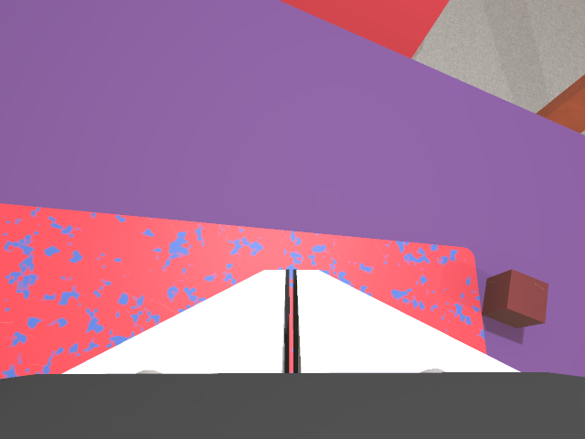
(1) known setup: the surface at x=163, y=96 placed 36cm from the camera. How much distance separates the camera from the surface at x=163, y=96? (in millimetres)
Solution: 360 mm
